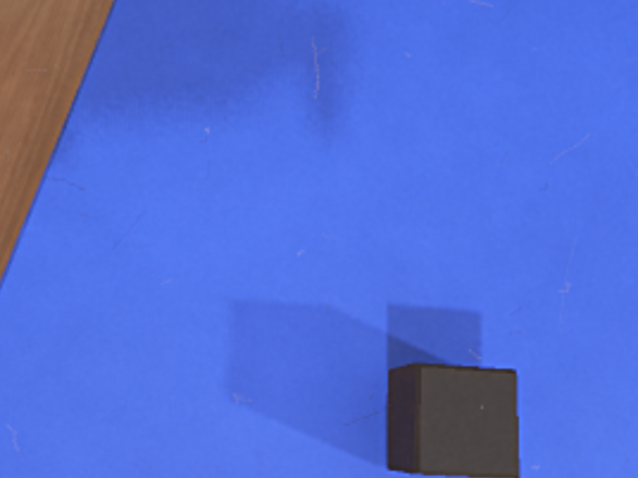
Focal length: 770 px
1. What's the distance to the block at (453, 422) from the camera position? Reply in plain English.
Its depth is about 25.3 centimetres.
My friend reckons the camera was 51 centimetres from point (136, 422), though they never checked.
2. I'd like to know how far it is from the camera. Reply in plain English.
I'd estimate 26.7 centimetres.
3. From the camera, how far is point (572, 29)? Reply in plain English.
I'd say 34.2 centimetres.
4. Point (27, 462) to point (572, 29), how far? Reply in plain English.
About 28 centimetres.
